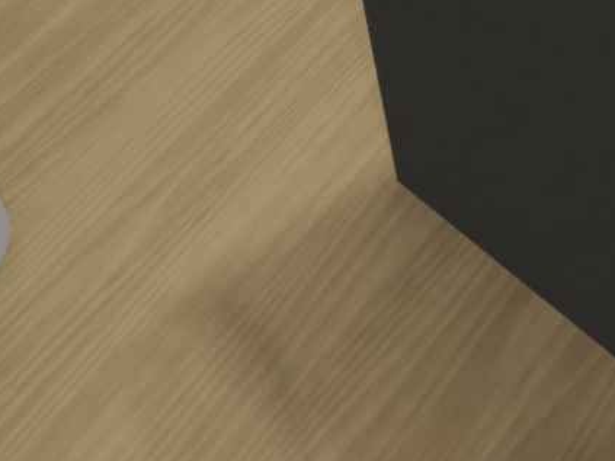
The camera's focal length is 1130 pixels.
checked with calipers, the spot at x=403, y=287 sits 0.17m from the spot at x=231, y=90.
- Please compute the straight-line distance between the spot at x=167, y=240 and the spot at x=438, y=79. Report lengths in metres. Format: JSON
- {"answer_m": 0.159}
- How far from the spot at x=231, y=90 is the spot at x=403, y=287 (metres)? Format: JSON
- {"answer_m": 0.17}
